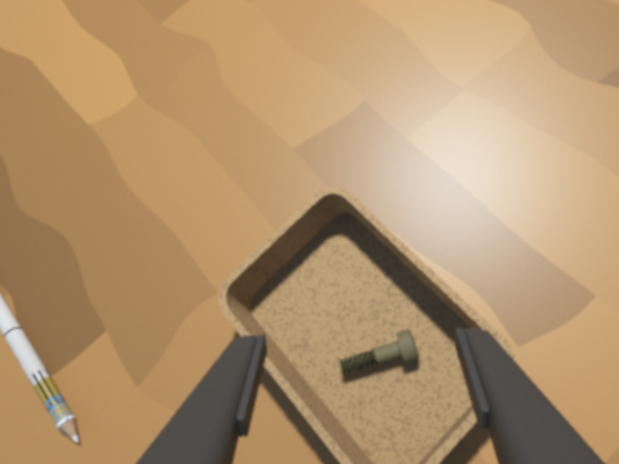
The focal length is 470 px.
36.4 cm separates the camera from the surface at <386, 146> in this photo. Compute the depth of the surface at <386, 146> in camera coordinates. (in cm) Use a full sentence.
The scene depth at the surface at <386, 146> is 36.4 cm.
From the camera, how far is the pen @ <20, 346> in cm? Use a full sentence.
The scene depth at the pen @ <20, 346> is 38.7 cm.
